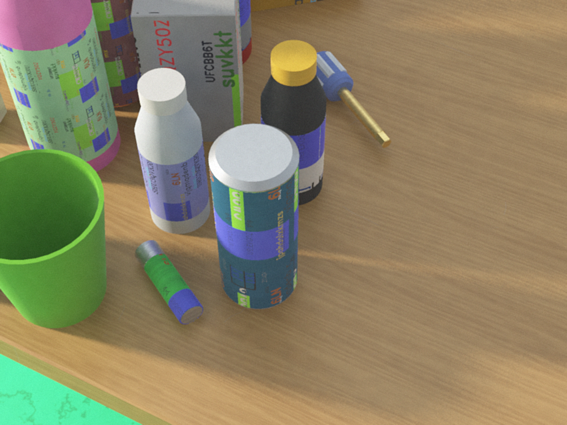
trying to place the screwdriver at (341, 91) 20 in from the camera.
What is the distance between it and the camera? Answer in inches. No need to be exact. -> 28
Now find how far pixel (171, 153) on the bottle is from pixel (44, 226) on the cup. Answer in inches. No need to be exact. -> 4
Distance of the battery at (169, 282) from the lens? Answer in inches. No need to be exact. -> 23
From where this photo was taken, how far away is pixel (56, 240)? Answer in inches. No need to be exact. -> 24
